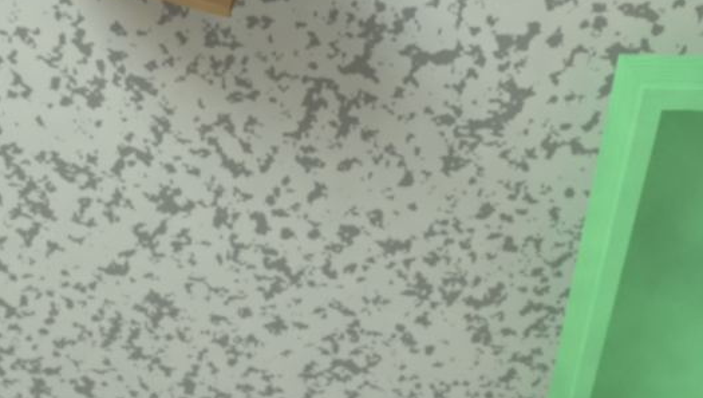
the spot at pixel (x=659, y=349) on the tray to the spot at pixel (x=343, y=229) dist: 113 millimetres
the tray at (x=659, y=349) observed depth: 253 millimetres
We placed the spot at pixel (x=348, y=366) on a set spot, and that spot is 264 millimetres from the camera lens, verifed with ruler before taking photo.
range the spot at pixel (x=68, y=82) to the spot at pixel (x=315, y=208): 77 millimetres
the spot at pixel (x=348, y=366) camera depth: 264 millimetres
